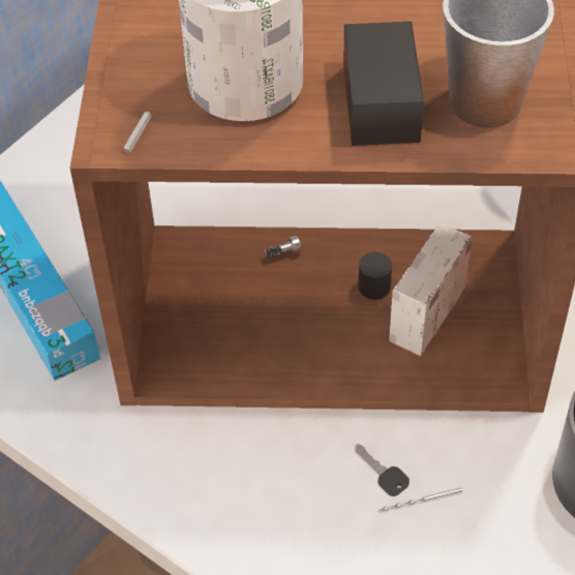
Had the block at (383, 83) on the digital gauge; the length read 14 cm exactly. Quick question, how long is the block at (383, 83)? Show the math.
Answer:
Real size ~ 14.0 cm, as given
No estimate is needed, so the answer is 14.0 cm.
